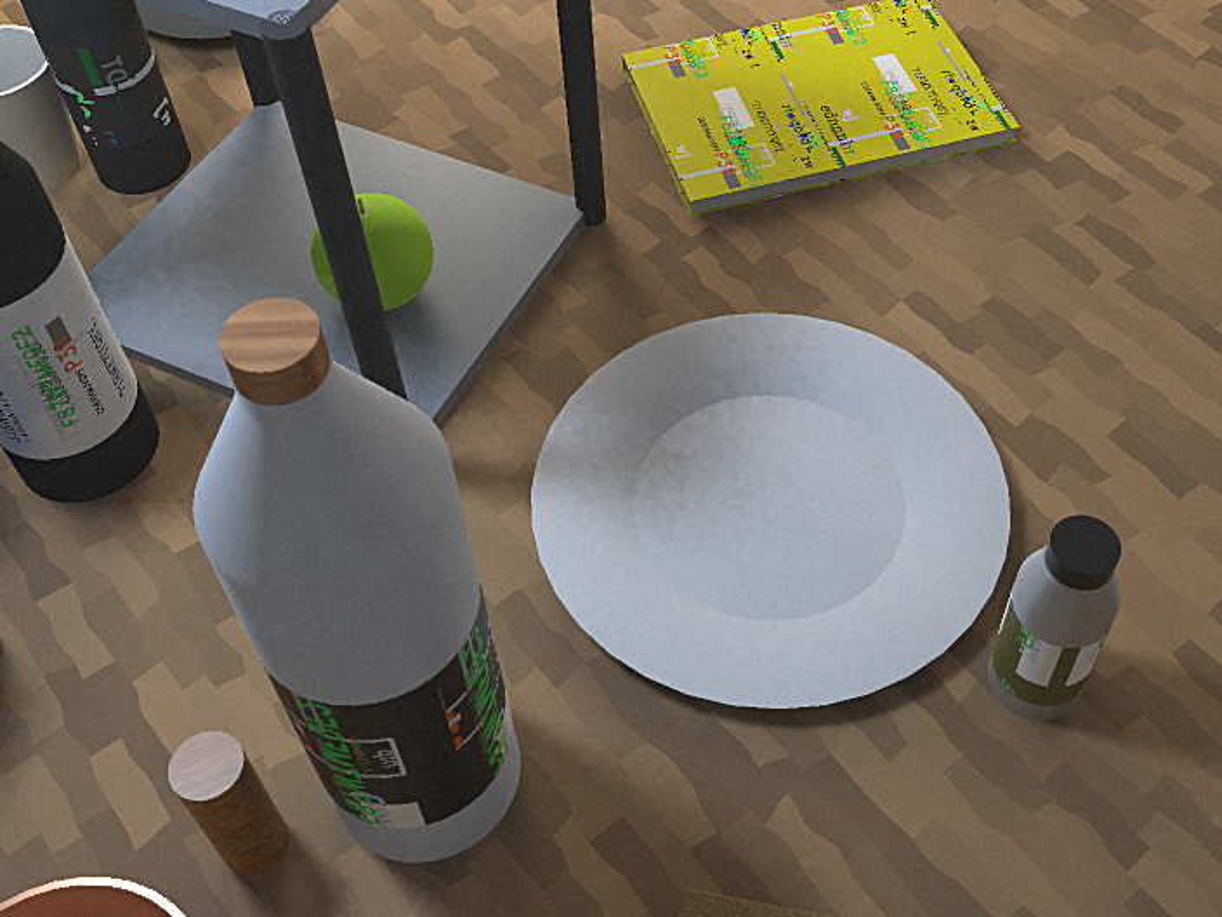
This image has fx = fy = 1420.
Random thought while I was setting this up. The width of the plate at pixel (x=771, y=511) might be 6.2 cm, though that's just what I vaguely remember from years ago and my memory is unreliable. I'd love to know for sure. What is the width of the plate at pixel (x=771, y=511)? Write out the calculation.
Depth: about 74.3 cm
Opposite edges: (532, 510), (1009, 510)
Span in pixels = 1009 - 532 = 477 px
Actual span = depth * span in pixels / focal length = 74.3 * 477 / 1420 = 25.0 cm
